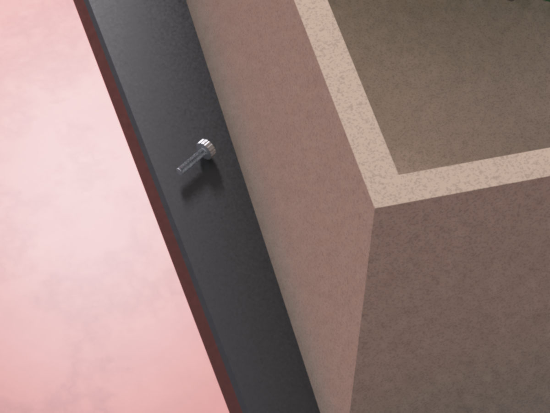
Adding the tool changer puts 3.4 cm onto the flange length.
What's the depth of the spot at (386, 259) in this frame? 52.8 cm
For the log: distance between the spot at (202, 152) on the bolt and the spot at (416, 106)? 10.9 cm
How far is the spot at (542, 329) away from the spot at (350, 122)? 12.1 cm
